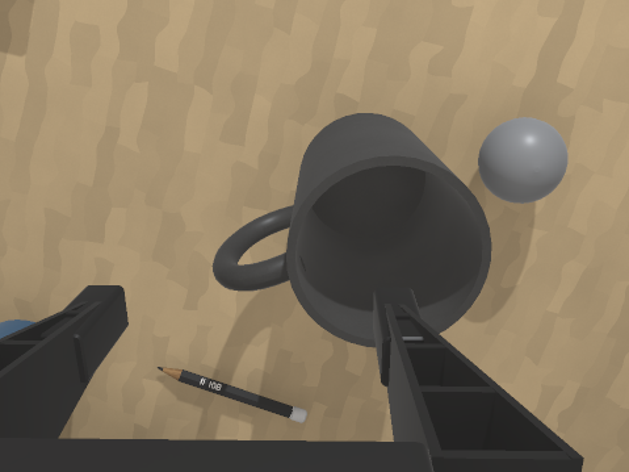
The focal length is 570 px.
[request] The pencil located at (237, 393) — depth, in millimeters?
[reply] That's 323 mm.
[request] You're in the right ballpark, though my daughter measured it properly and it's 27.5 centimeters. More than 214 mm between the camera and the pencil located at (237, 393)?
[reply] yep
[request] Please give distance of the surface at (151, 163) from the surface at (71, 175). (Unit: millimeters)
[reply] It comes to 35 mm.
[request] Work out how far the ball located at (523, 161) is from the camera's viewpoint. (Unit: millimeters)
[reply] It's 209 mm away.
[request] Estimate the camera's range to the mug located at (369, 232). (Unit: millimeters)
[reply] The depth is 250 mm.
